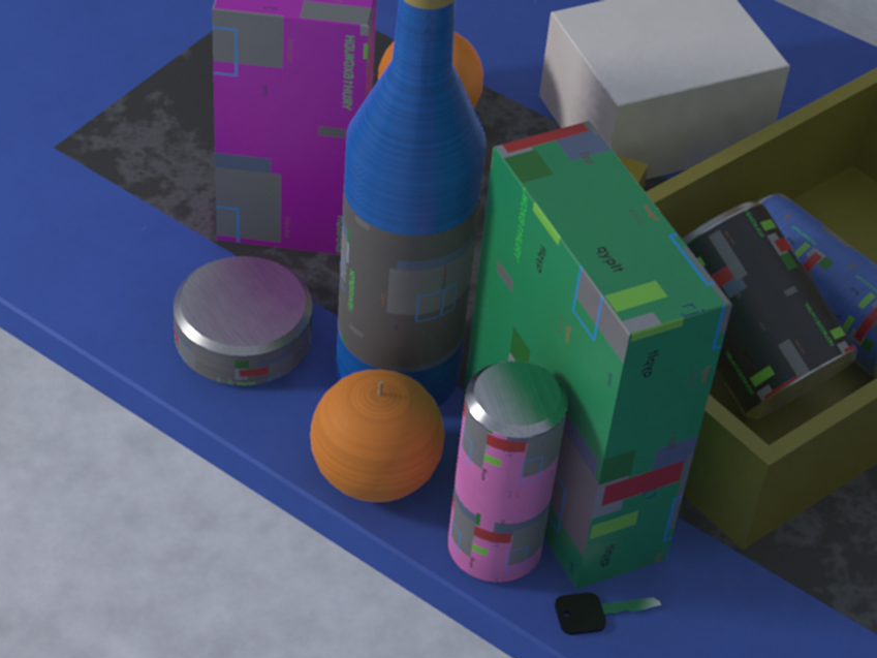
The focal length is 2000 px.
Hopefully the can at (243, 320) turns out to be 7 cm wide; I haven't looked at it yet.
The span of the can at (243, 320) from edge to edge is 8 cm.
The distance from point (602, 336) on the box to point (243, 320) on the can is 28 cm.
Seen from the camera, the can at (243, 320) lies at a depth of 121 cm.
